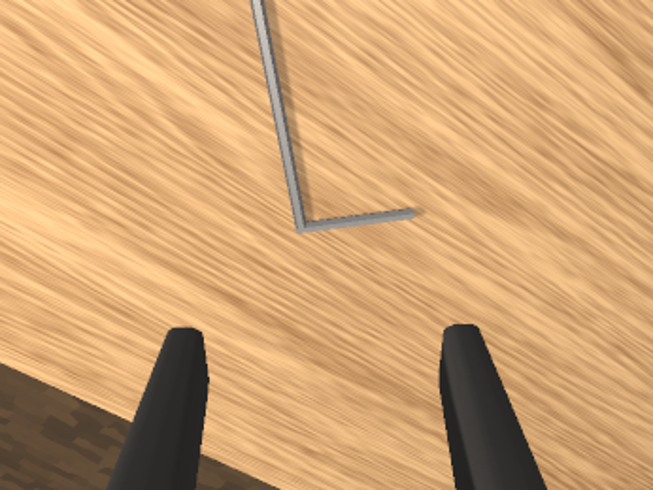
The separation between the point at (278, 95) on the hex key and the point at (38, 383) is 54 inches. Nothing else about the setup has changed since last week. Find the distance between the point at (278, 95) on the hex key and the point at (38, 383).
You said it's 54 inches.

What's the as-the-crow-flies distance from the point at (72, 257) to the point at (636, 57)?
It comes to 5.1 inches.

